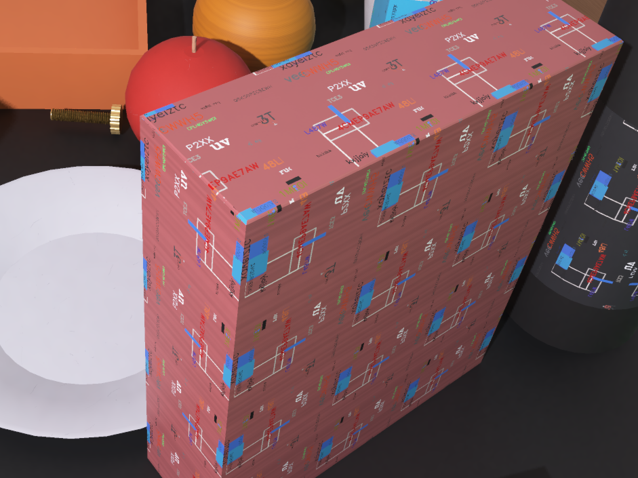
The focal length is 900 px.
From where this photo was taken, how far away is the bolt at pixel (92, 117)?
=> 57.5 cm.
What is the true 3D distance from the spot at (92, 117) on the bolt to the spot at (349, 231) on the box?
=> 32.8 cm.
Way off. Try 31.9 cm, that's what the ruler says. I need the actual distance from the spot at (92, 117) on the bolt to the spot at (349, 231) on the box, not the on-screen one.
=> 31.9 cm.
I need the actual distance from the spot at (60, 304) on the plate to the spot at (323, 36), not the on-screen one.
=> 30.5 cm.
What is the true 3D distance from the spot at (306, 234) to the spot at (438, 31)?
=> 9.9 cm.
